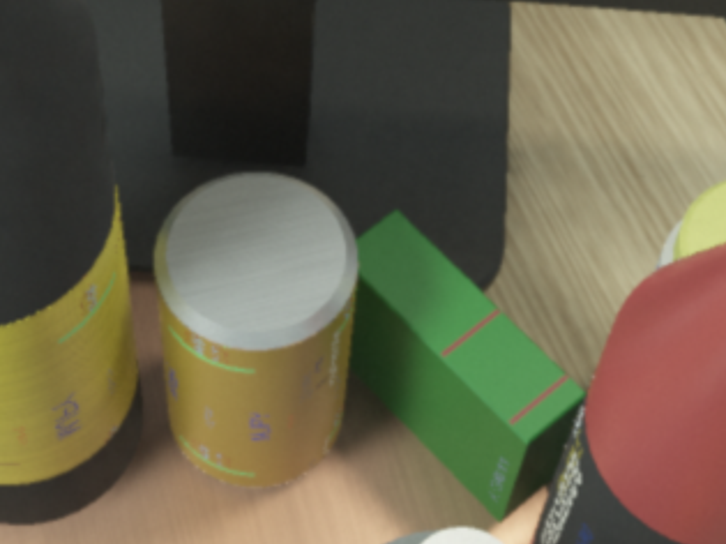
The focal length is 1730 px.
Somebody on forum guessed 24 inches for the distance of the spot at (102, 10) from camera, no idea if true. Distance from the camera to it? ~29.2 inches.
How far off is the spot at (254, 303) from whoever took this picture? ~21.6 inches.
